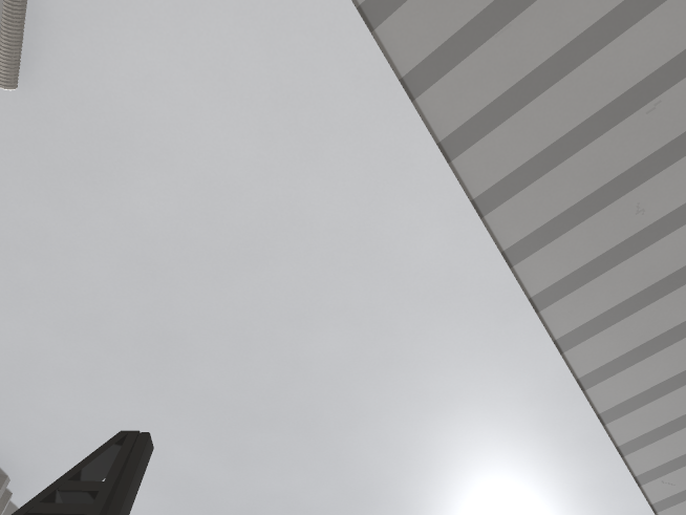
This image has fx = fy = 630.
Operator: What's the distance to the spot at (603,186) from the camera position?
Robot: The depth is 17.4 centimeters.
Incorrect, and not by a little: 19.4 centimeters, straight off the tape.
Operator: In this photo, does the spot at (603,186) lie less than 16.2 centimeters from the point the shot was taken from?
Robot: No.
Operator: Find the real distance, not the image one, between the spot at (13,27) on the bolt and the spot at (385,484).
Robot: Straight line: 21.9 centimeters.
